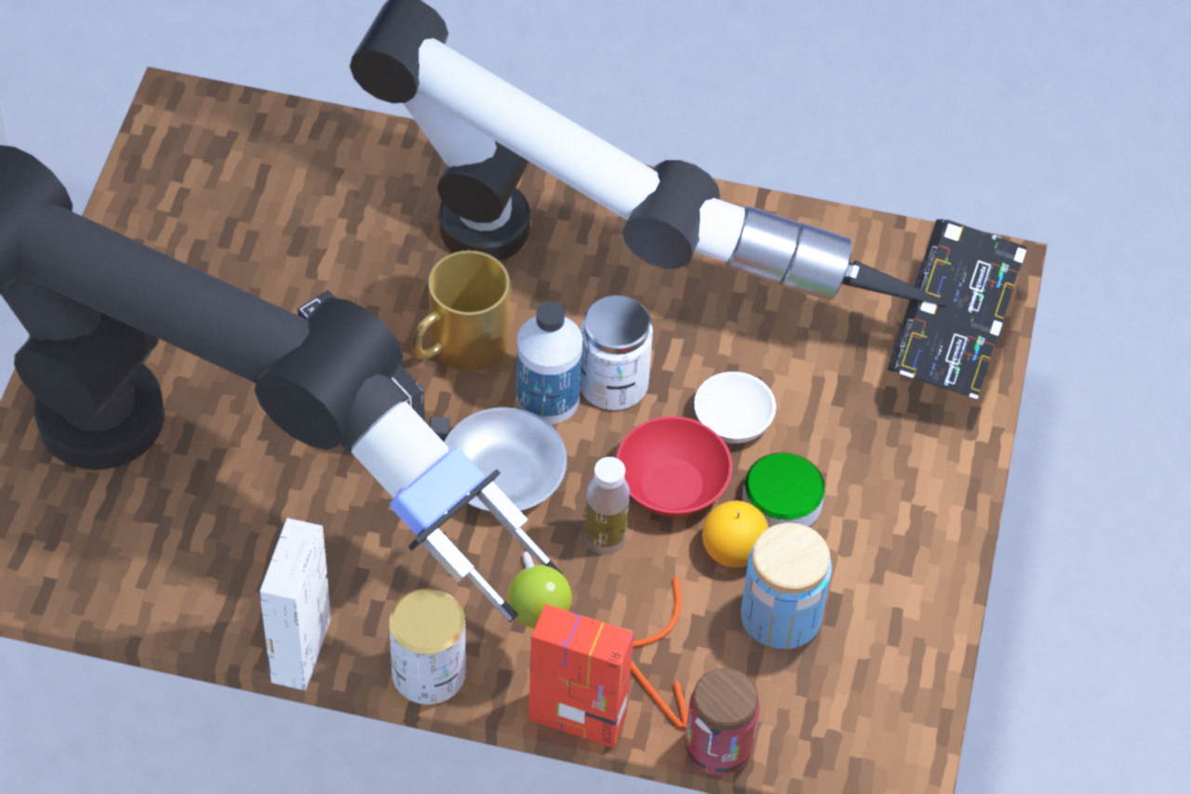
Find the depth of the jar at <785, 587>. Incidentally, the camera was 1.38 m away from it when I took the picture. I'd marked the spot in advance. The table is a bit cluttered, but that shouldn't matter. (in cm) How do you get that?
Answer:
Distance from the camera: about 138.0 cm (given)
So the depth is 138.0 cm.
